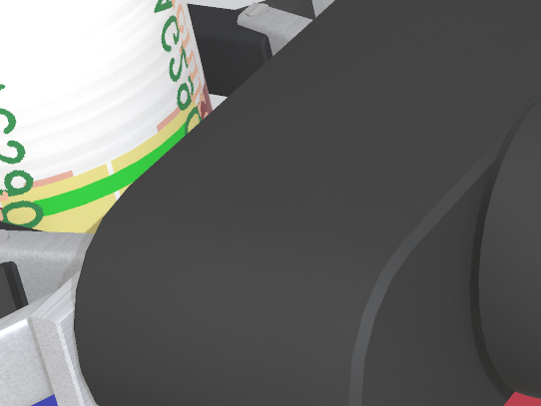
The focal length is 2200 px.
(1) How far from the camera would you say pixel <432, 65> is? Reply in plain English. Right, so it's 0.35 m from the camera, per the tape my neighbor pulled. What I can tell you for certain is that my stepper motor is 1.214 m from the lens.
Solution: The camera is 0.35 m from pixel <432, 65>.
